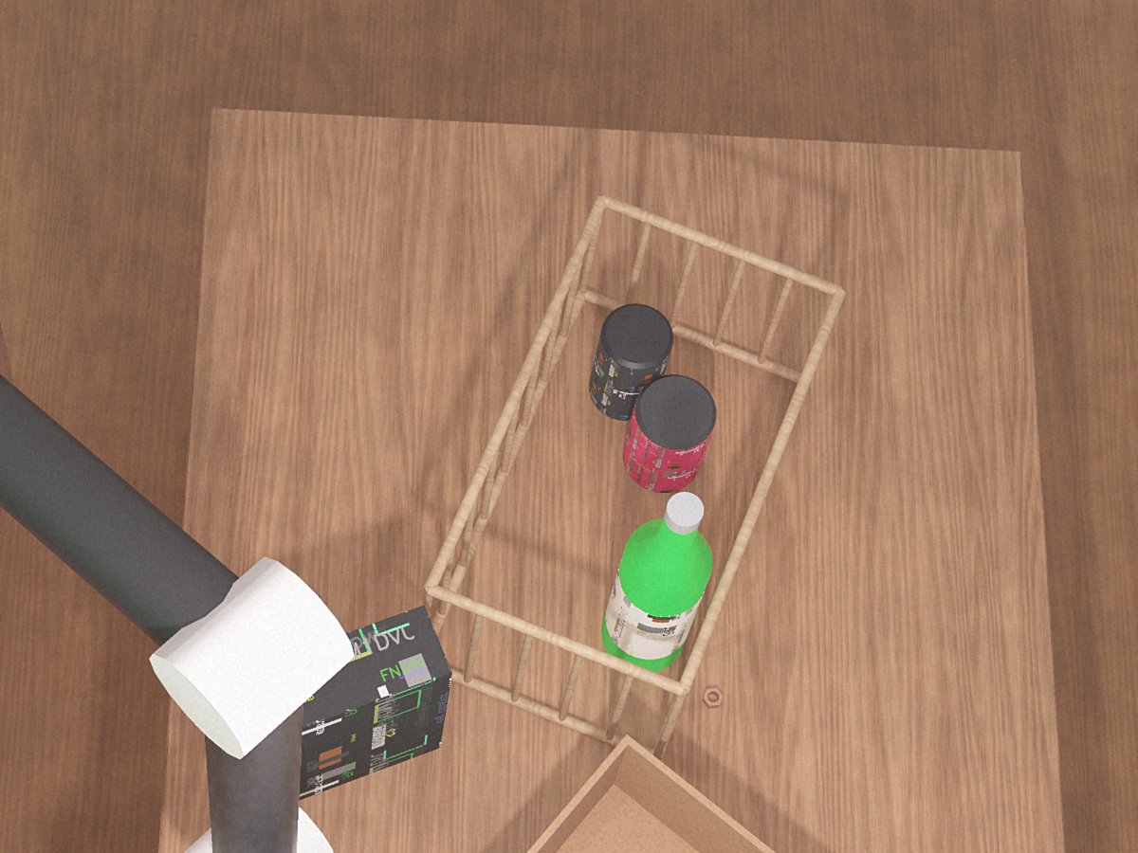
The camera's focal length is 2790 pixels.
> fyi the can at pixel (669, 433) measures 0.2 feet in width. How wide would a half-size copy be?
0.1 feet.
